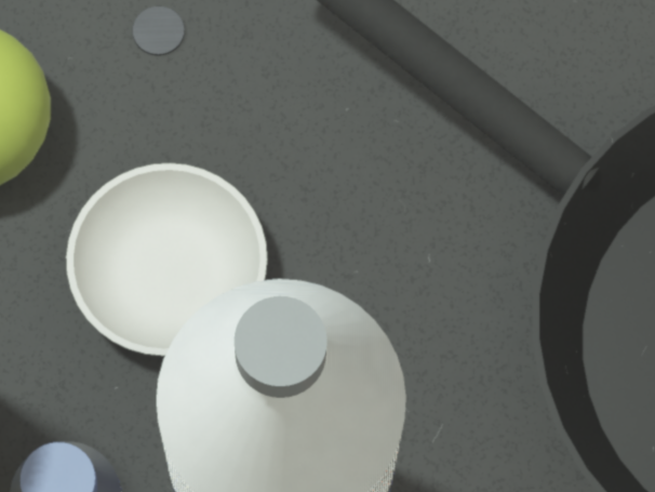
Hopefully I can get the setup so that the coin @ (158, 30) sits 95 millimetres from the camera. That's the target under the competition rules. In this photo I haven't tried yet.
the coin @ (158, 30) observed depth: 1135 millimetres.
